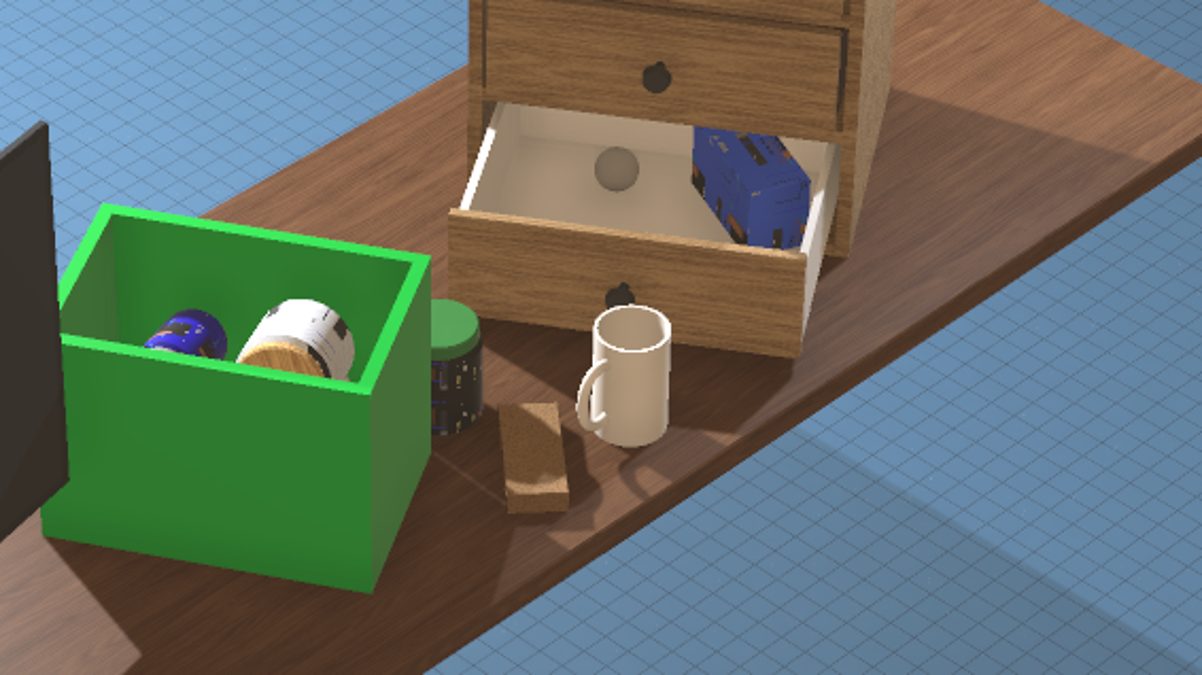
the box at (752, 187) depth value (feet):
14.4
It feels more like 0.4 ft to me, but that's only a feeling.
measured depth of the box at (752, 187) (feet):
14.4
